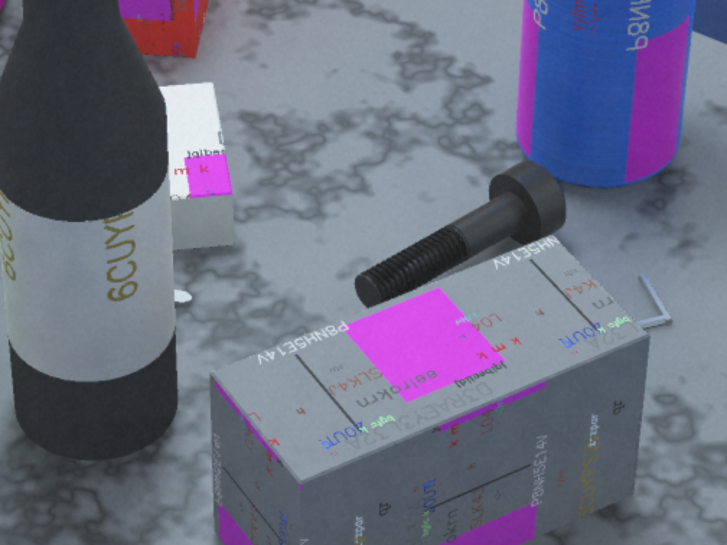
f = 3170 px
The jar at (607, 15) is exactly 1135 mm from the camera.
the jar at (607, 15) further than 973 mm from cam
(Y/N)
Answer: Y.
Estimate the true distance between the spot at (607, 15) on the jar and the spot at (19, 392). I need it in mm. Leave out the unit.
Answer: 250
